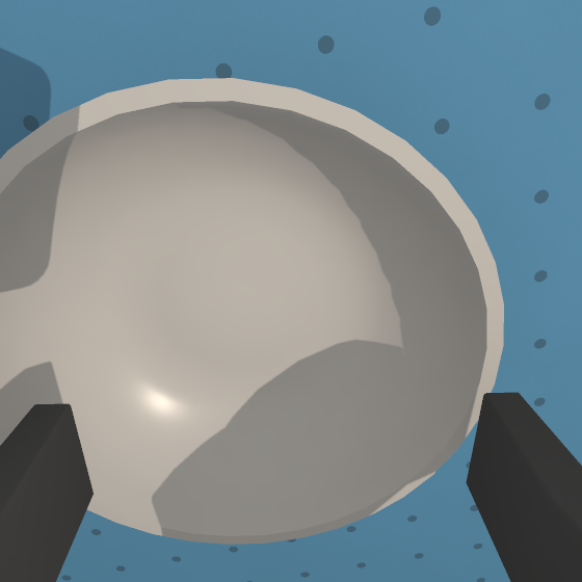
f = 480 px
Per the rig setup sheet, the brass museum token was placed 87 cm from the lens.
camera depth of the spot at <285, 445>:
12.6 cm
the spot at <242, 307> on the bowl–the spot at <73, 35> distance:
6.5 cm
